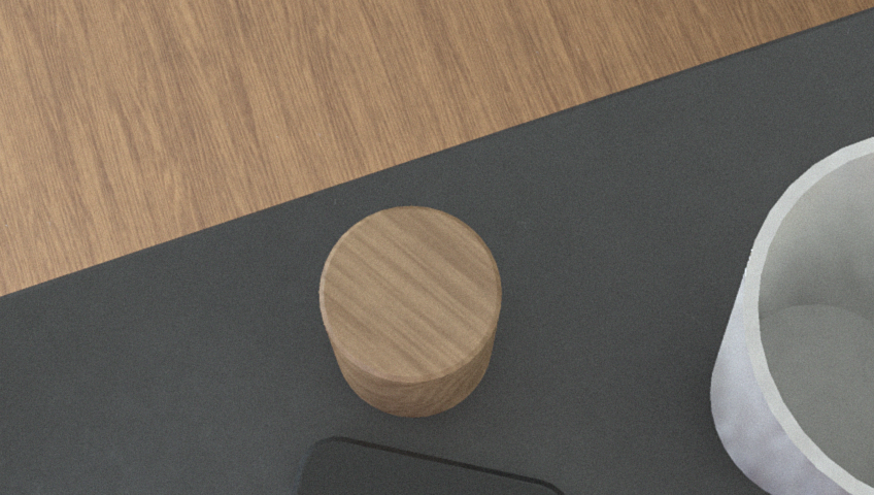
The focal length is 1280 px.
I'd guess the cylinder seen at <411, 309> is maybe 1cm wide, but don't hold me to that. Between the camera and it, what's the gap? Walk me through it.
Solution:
Actual span ≈ 4.1 cm
Edges: (322, 311), (499, 311)
Span in pixels = 499 - 322 = 177 px
Distance from the camera = focal length · actual span / span in pixels = 1280 · 4.1 / 177 = 29.6 cm
